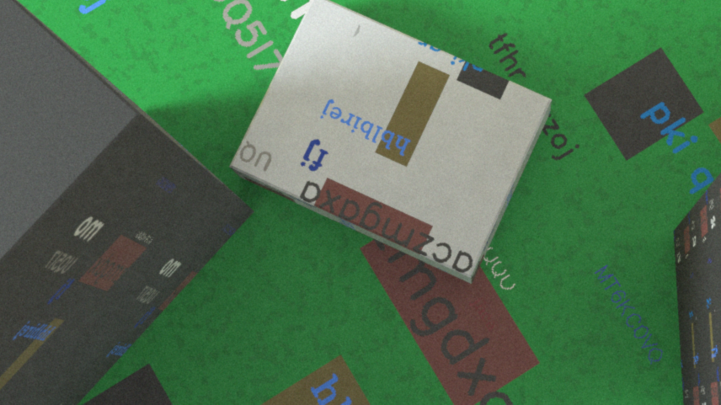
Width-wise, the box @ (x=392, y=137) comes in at 9.6 centimeters.
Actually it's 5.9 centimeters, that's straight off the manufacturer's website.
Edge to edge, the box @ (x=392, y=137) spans 5.9 centimeters.
